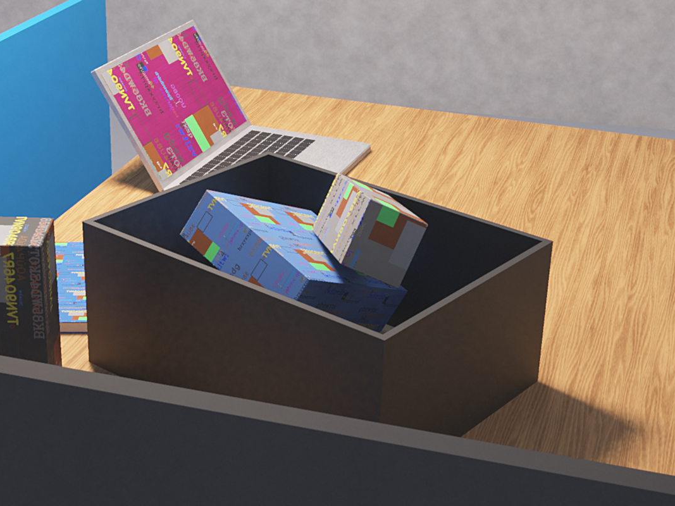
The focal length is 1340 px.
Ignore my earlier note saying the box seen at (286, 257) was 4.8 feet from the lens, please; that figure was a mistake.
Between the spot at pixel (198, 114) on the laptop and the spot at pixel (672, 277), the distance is 2.5 feet.
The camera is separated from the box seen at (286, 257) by 4.5 feet.
